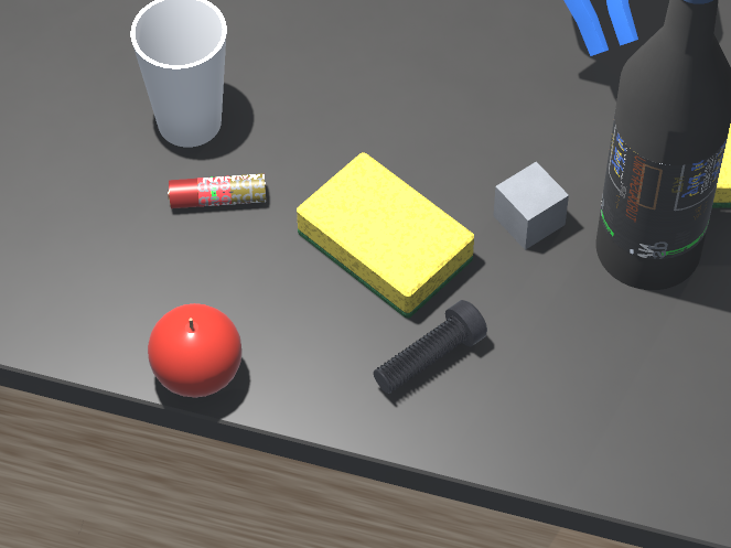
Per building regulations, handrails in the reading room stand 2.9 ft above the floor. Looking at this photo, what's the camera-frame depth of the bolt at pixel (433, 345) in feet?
4.9

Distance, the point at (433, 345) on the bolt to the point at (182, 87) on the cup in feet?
0.9

